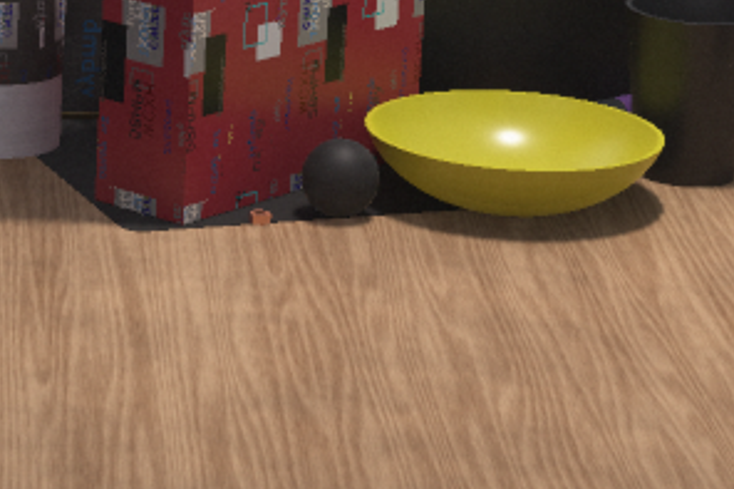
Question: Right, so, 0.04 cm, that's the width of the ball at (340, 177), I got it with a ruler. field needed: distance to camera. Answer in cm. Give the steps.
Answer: 0.04 cm can't be right, so I'll go by the picture.
True span: about 3.9 cm
Edge pixels: (301, 178), (378, 178)
Apparent span = 378 - 301 = 77 px
Focal length: about 3860 px
Distance = focal length * true span / apparent span = 3860 * 3.9 / 77 = 195.5 cm
